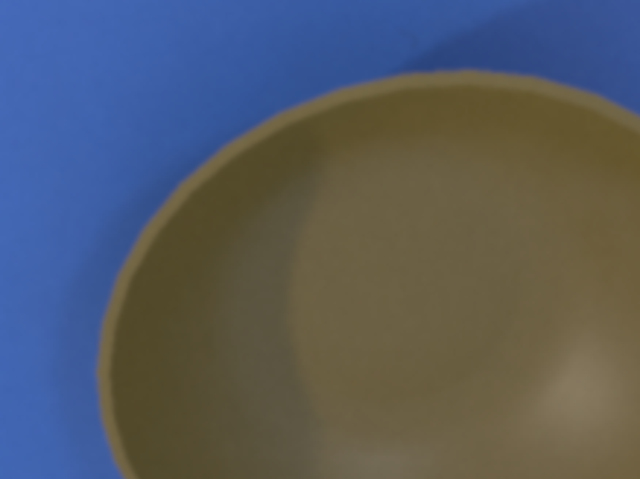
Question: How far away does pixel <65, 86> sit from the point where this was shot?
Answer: 300 millimeters

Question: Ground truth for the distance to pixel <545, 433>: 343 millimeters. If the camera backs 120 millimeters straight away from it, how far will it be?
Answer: 463 millimeters

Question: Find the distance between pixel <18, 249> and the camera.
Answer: 318 millimeters

